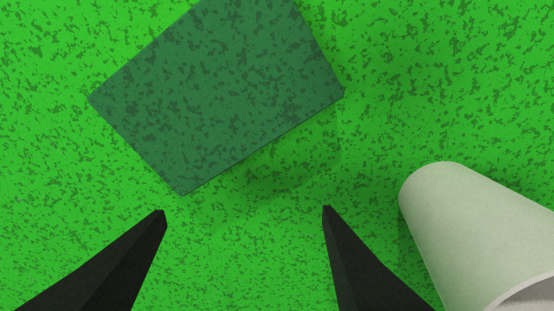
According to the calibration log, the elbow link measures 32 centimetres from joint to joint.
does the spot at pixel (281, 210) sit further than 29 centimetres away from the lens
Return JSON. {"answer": false}
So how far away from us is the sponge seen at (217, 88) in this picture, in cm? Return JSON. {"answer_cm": 12}
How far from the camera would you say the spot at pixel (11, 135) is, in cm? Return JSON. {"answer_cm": 17}
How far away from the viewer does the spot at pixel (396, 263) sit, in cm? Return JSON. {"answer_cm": 21}
